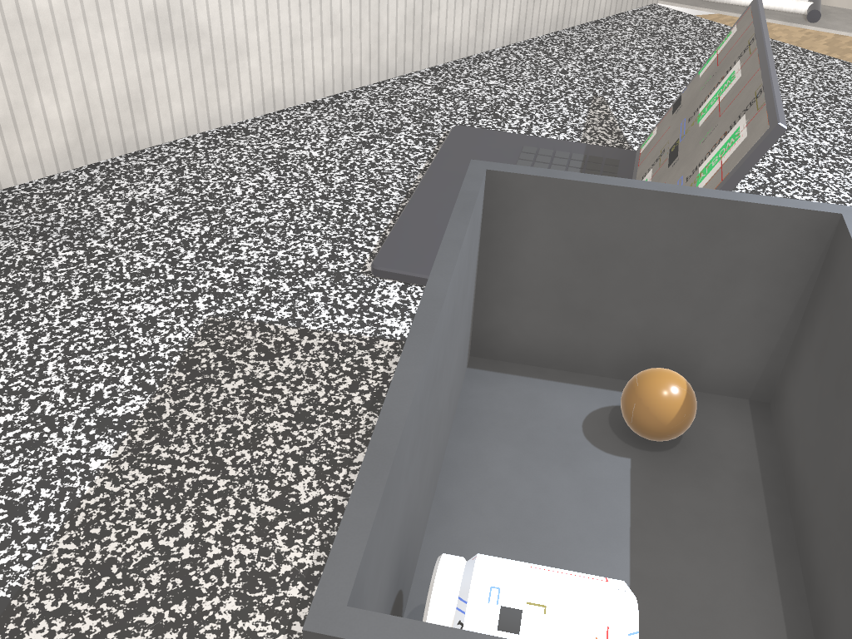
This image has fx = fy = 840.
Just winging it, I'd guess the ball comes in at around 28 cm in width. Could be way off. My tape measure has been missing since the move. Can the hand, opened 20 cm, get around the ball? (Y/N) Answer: Y.
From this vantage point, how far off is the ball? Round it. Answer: The camera is separated from the ball by 58 cm.
